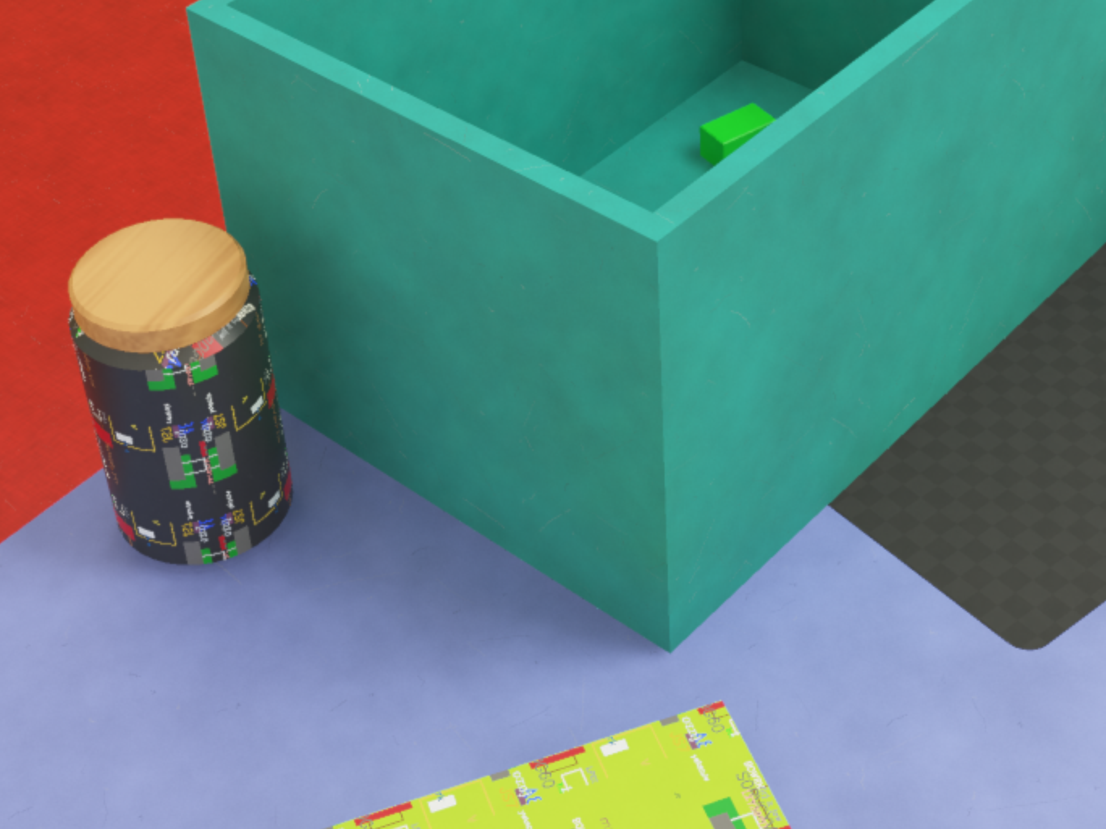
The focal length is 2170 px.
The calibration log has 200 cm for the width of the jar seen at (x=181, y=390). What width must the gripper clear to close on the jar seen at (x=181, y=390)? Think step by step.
200 cm can't be right, so I'll go by the picture.
Depth ~ 92.0 cm
Endpoints: (91, 413), (272, 369)
Size in pixels = sqrt((272 - 91)**2 + (413 - 369)**2) = 186 px
Actual size = depth * size in pixels / focal length = 92.0 * 186 / 2170 = 7.9 cm
